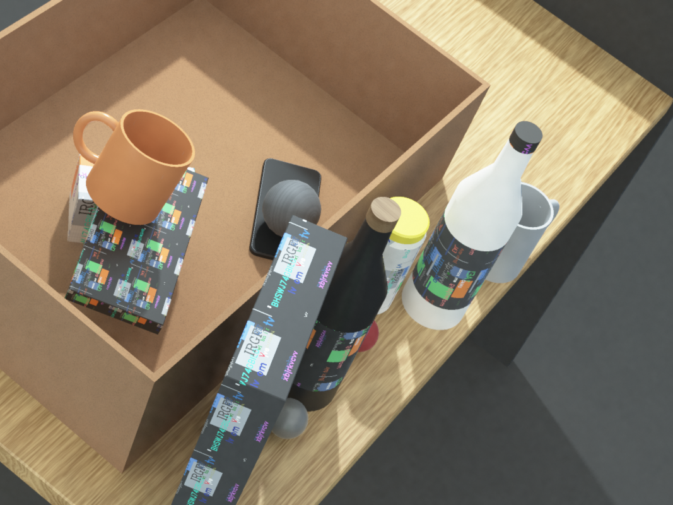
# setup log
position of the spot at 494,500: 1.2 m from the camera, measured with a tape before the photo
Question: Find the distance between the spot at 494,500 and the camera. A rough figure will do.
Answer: Based on your figure, 1.2 m.

